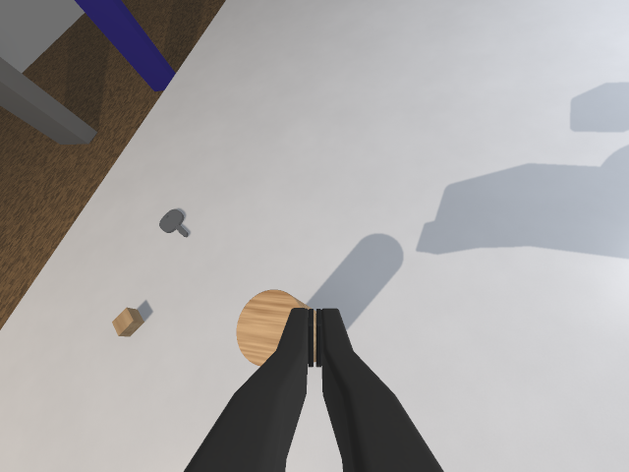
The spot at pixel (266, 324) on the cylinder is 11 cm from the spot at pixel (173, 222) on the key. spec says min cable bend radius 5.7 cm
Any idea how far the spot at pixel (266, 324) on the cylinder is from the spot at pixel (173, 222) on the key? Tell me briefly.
According to the information above, 11 cm.
